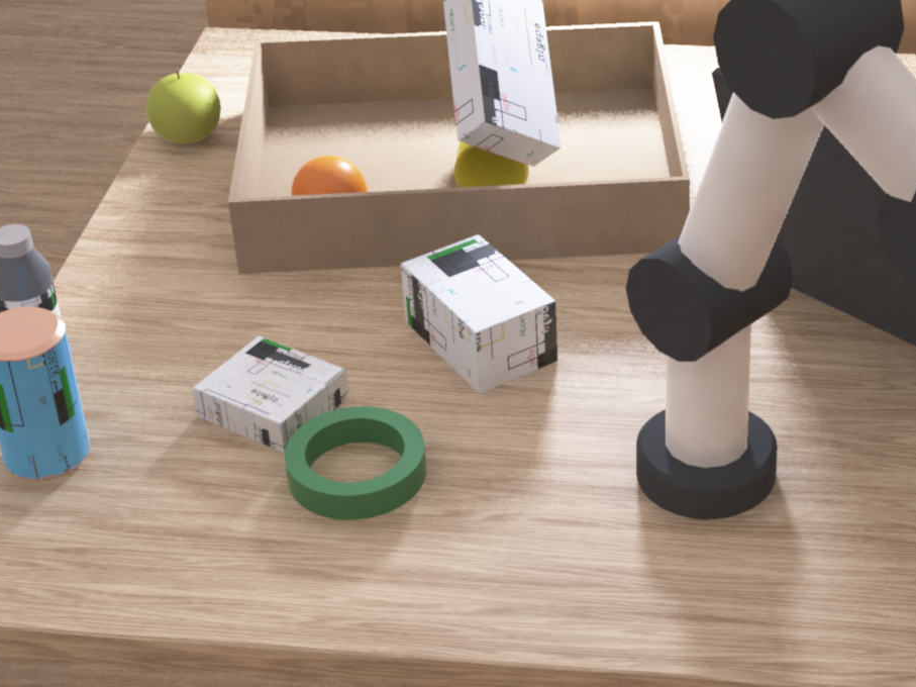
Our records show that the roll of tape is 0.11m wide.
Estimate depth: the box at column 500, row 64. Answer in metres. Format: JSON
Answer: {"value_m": 1.86}
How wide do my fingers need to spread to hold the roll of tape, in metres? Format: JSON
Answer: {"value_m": 0.11}
